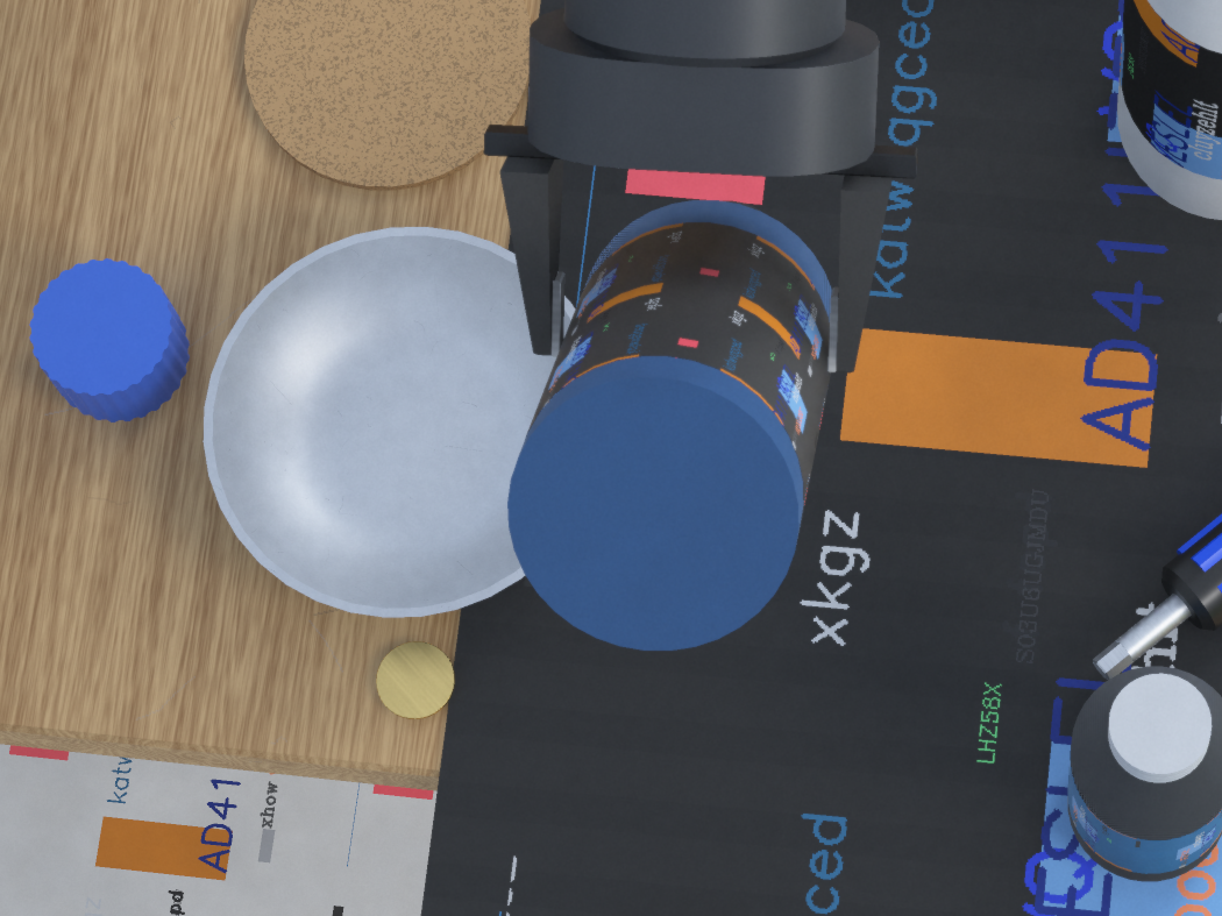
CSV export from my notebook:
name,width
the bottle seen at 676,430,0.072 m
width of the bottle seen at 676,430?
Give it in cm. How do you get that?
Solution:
Physical size = 7.2 cm, as given
There's nothing to calculate: the width is 7.2 cm.
